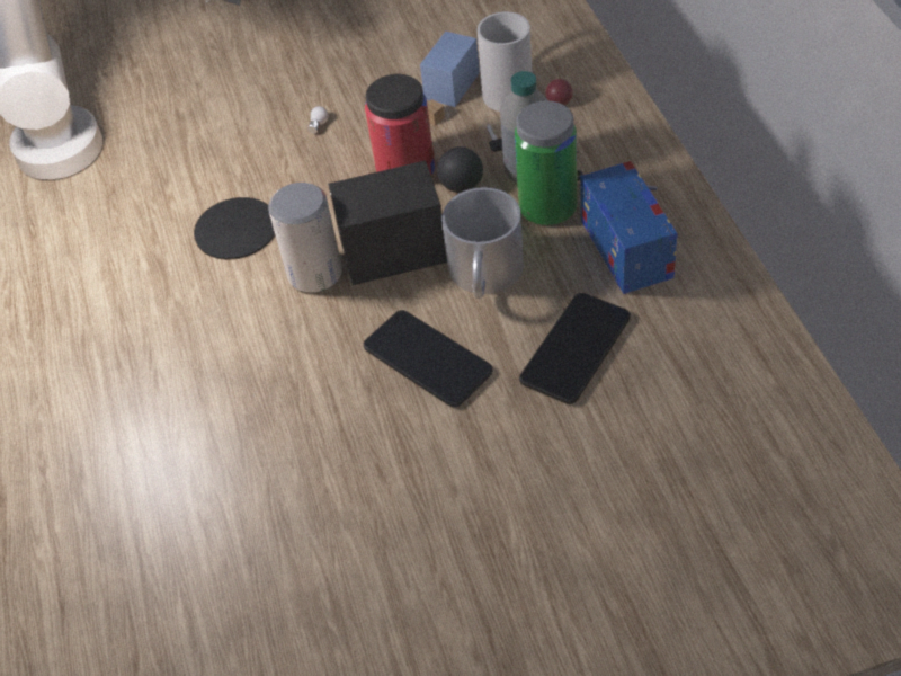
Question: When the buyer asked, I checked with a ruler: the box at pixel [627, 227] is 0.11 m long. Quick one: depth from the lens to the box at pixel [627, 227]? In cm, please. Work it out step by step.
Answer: True span = 11.0 cm (from the question)
Edge pixels: (597, 171), (660, 282)
Span in the image = √((660 − 597)² + (282 − 171)²) = 128 px
Focal length ≈ 1260 px
Depth = focal length × true span / span in the image = 1260 × 11.0 / 128 = 108.3 cm
